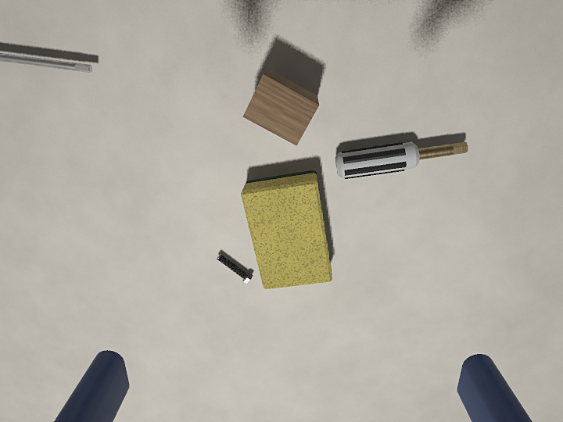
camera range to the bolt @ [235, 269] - 33 centimeters.
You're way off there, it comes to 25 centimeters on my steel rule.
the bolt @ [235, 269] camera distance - 25 centimeters.
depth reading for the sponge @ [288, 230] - 22 centimeters.
